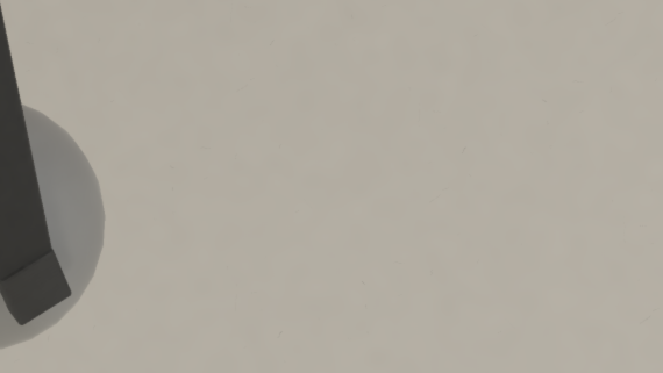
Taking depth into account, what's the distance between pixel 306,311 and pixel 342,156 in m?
0.12 meters
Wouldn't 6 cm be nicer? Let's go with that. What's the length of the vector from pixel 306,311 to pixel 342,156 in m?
0.12 meters
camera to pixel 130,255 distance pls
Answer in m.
2.11 meters
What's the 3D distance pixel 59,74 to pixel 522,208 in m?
0.35 meters
